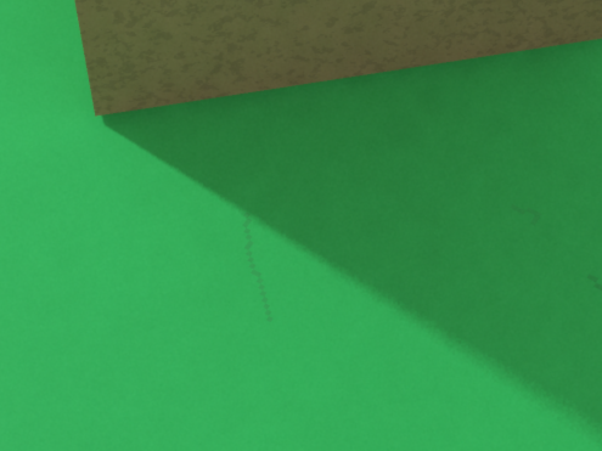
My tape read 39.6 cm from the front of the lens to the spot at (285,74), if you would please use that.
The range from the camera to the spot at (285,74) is 39.6 cm.
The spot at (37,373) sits 37.3 cm from the camera.
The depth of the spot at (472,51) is 40 cm.
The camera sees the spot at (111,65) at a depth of 38.5 cm.
